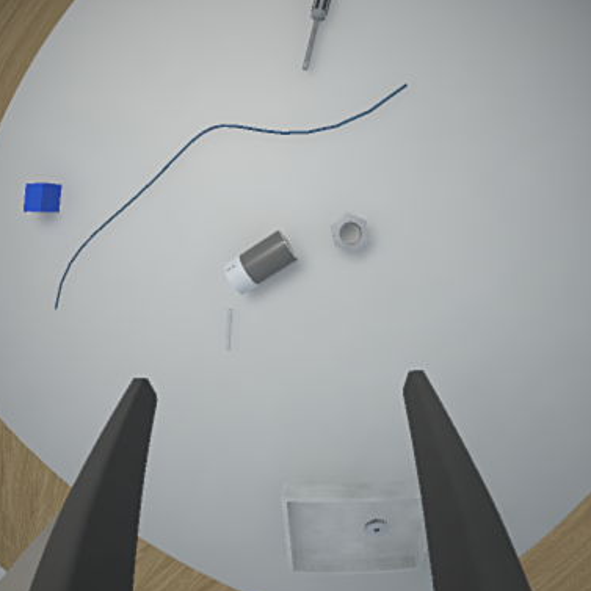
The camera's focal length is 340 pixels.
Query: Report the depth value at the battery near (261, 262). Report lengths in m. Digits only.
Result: 0.295
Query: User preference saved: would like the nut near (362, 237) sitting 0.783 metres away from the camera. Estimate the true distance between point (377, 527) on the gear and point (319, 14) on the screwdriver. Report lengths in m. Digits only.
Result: 0.605
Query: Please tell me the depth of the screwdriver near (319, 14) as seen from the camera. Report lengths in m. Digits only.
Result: 0.262
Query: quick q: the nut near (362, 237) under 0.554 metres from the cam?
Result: Yes
